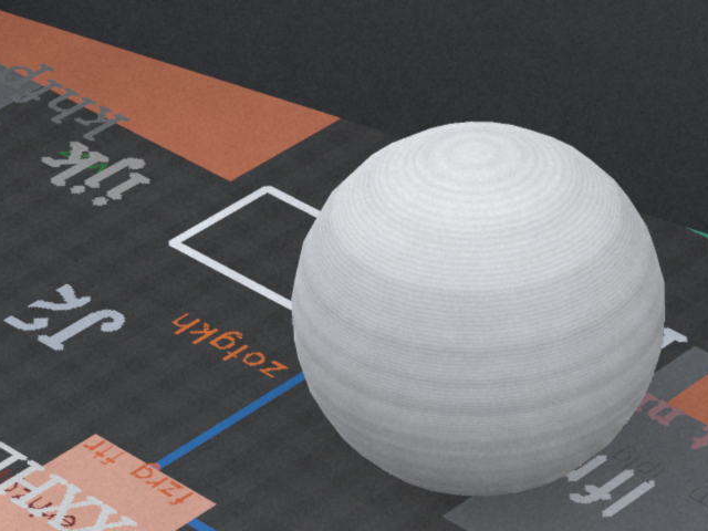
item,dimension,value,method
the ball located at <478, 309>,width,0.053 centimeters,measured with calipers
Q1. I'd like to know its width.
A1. 0.053 centimeters can't be right. It looks like about 6.5 centimeters.

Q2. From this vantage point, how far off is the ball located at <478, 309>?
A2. ~64.6 centimeters

